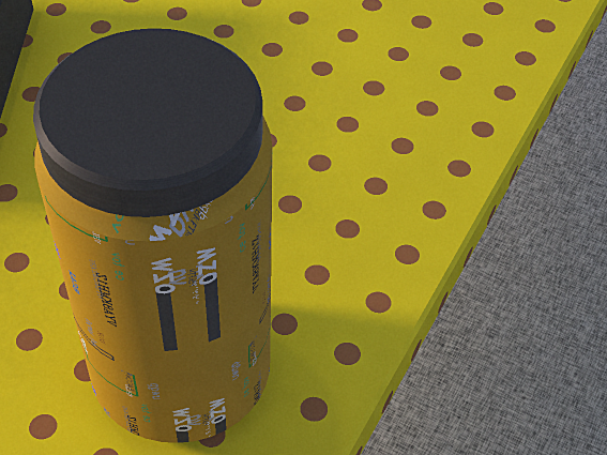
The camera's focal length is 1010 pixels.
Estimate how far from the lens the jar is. about 27.9 centimeters
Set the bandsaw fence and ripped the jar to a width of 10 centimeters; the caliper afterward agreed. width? 10 centimeters
